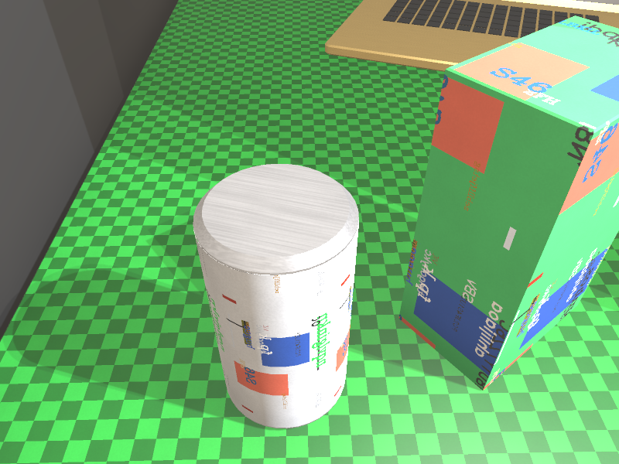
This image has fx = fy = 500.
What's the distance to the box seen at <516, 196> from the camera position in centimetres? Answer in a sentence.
The box seen at <516, 196> sits 20 cm from the camera.

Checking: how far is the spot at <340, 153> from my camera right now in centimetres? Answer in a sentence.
The spot at <340, 153> sits 45 cm from the camera.

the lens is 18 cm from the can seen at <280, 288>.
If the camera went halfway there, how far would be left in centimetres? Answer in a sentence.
That would be 9 cm.

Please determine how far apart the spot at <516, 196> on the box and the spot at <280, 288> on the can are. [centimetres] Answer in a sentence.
The straight-line distance between the spot at <516, 196> on the box and the spot at <280, 288> on the can is 10 cm.

